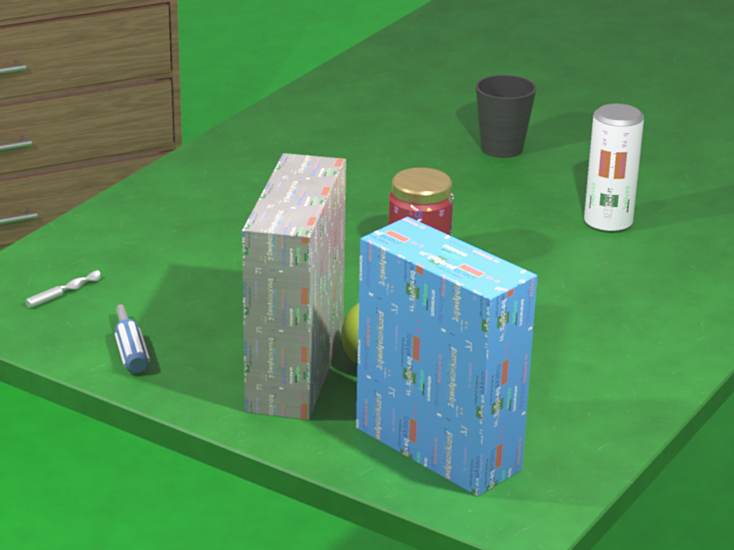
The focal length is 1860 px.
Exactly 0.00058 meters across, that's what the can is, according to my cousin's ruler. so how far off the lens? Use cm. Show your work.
0.00058 meters can't be right, so I'll go by the picture.
Actual size ≈ 5.1 cm
Edges: (589, 165), (637, 170)
Size in pixels = sqrt((637 - 589)^2 + (170 - 165)^2) = 48 px
Depth = focal length * actual size / size in pixels = 1860 * 5.1 / 48 = 197.6 cm
